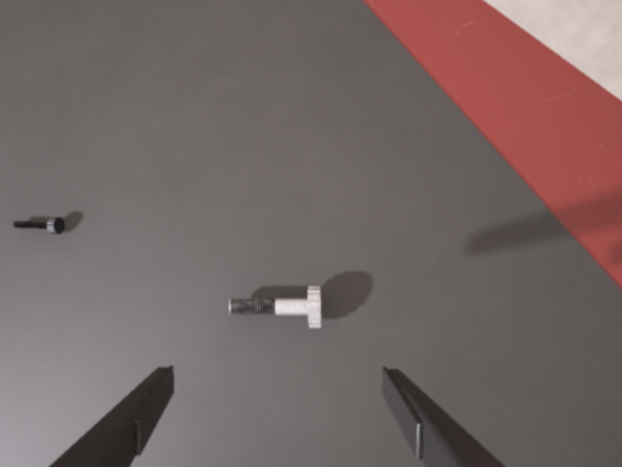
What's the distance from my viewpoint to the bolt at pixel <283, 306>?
231 mm
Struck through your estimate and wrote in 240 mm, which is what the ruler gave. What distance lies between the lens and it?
240 mm
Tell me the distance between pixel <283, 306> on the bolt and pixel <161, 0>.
267 mm
